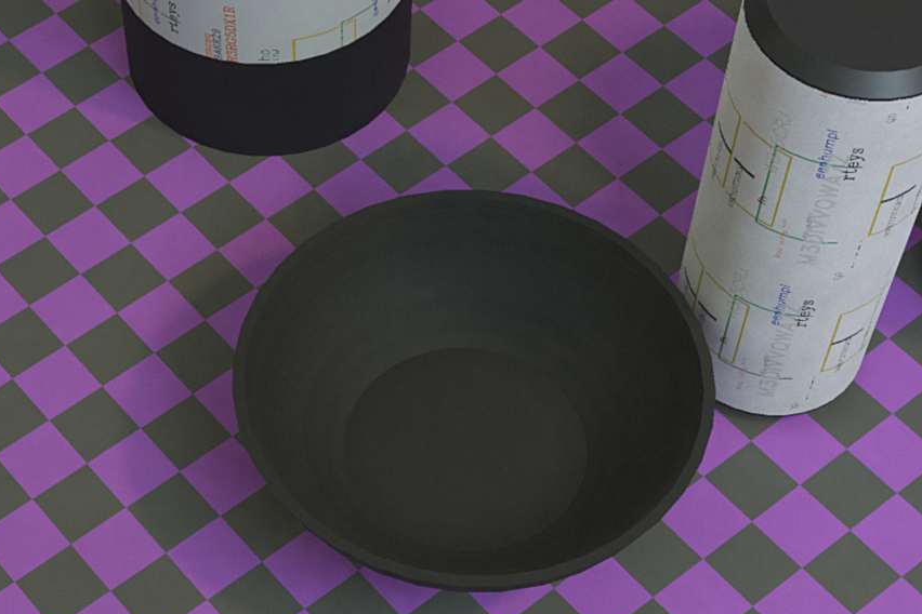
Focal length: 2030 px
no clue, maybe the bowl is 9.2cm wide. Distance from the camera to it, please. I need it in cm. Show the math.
Real size ~ 12.2 cm
Endpoints: (232, 390), (715, 390)
Apparent size = 715 - 232 = 483 px
Distance = focal length * real size / apparent size = 2030 * 12.2 / 483 = 51.3 cm
